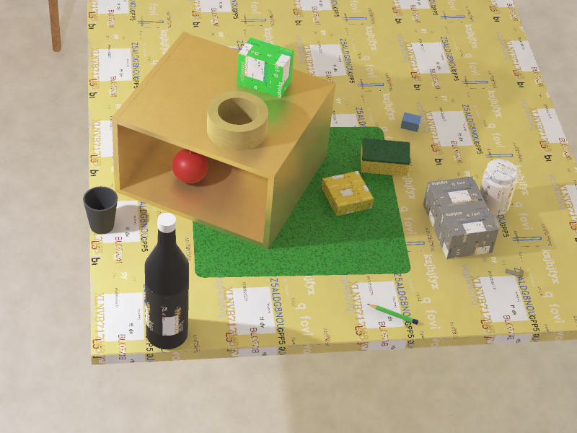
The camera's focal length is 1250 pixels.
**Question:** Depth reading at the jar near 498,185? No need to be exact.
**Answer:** 247 centimetres

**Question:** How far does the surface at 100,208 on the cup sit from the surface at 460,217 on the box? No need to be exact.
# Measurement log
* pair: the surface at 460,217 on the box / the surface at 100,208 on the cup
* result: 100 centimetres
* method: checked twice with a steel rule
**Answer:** 100 centimetres

